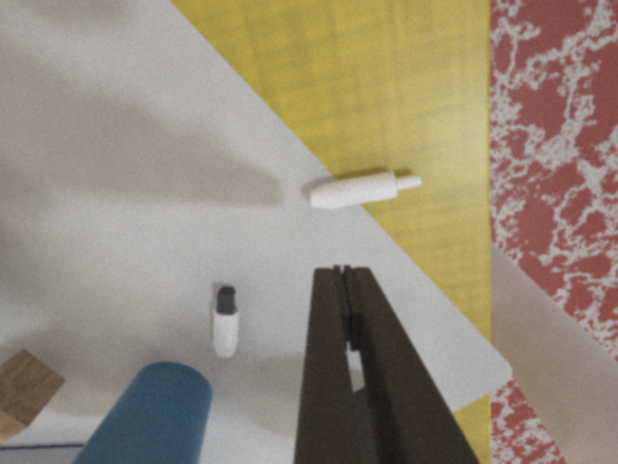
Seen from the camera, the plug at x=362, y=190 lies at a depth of 13.7cm.
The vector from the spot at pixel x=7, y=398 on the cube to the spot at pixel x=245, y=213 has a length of 16cm.
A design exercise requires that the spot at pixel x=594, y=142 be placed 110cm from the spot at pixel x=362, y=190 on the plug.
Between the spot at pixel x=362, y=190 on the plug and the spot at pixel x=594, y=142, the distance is 108.1cm.
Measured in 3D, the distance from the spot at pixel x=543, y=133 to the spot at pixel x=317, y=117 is 99.7cm.
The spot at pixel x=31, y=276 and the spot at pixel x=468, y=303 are 22.3cm apart.
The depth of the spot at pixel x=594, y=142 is 90.1cm.
